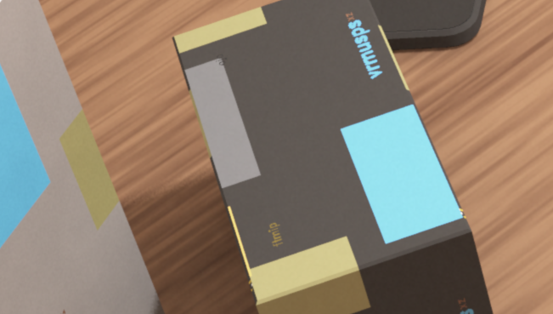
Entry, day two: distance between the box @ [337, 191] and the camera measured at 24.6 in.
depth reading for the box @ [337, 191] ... 24.6 in
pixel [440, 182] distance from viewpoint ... 24.3 in
